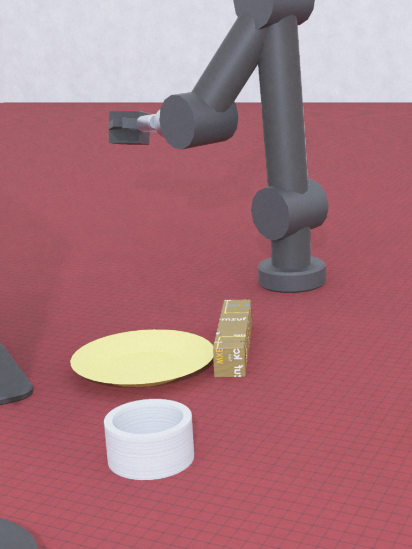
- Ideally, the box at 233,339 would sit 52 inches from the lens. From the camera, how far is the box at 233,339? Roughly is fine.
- Roughly 47 inches.
